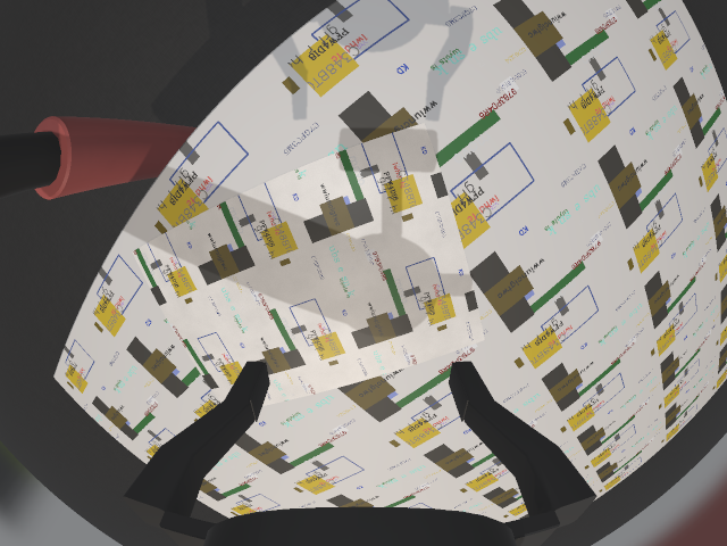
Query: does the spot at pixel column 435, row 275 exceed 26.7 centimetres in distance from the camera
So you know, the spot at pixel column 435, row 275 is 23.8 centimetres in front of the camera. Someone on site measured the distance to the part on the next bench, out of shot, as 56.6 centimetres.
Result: nope
